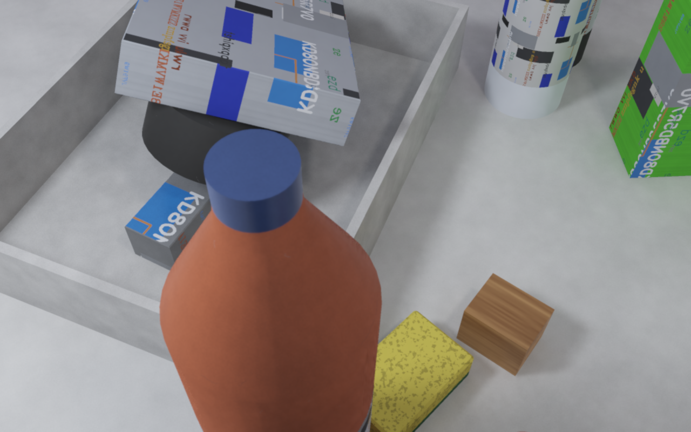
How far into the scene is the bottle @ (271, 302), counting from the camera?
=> Roughly 233 millimetres.
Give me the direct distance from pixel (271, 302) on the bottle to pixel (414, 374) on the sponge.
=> Roughly 267 millimetres.
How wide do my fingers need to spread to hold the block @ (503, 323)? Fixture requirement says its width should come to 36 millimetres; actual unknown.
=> Roughly 53 millimetres.
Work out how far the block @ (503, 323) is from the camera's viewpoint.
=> Roughly 487 millimetres.
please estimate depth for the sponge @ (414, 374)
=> Roughly 477 millimetres.
